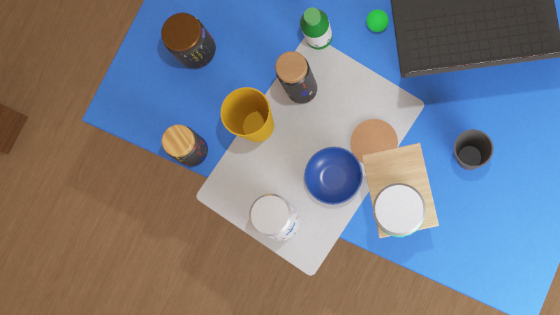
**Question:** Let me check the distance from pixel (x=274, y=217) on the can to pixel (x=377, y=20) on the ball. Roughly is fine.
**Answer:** 0.4 meters

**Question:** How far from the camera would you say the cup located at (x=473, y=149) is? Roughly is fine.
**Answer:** 1.4 meters

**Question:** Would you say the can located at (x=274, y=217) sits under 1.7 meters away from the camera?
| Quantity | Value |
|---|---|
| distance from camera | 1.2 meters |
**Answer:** yep

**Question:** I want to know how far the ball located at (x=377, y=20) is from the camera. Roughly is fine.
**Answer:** 1.3 meters

